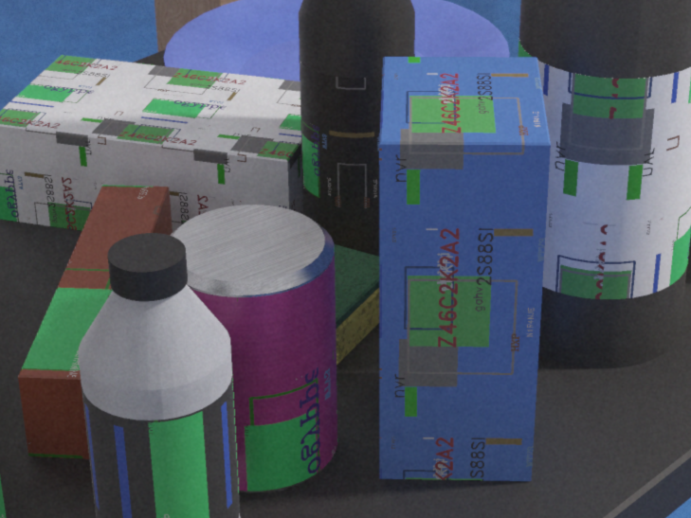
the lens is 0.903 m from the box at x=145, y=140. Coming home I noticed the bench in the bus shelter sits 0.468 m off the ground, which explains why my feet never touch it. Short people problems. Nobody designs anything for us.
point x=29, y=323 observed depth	0.86 m.
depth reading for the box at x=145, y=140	0.903 m.
